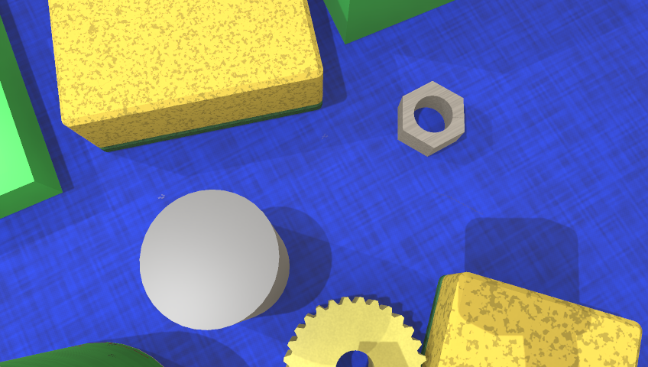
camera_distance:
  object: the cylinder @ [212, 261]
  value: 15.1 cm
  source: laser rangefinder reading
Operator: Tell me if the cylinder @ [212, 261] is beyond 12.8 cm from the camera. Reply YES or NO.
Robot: YES
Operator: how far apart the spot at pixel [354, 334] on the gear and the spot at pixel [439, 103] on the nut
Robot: about 10.3 cm
